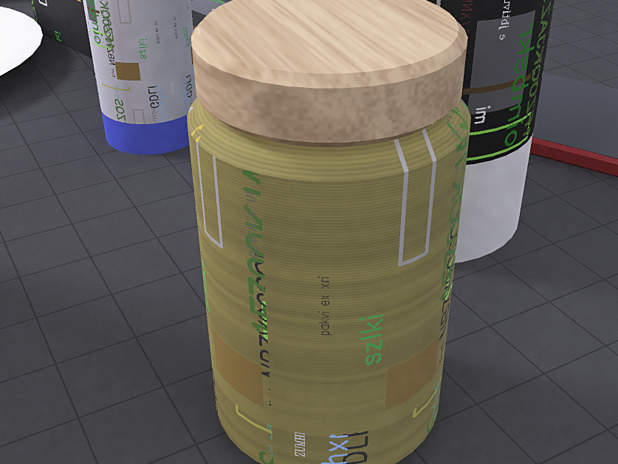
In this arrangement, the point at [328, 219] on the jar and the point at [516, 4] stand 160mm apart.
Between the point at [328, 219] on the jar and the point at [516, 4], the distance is 160mm.
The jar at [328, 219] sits 211mm from the camera.
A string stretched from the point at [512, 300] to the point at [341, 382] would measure 143mm.
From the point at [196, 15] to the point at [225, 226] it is 342mm.
